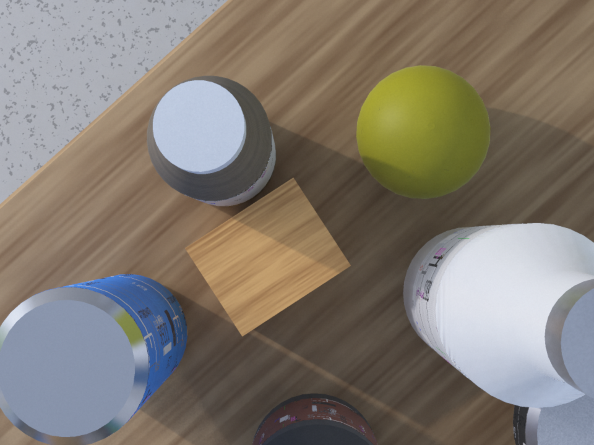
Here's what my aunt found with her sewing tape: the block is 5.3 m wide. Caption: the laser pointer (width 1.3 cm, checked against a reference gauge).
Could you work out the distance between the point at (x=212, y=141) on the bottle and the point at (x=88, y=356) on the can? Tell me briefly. 8.1 cm
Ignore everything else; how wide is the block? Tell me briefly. 5.3 m can't be right. It looks like about 5.3 cm.
